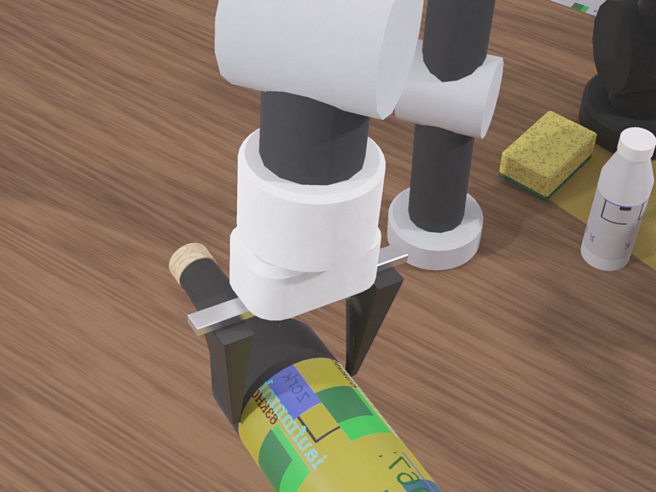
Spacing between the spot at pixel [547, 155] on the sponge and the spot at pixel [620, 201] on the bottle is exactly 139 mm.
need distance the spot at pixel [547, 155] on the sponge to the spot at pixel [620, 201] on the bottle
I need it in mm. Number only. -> 139
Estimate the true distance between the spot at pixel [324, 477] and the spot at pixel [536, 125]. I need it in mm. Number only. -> 600
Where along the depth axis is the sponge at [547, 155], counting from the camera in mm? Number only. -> 1016
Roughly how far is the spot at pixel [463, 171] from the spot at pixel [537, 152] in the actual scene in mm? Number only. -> 155
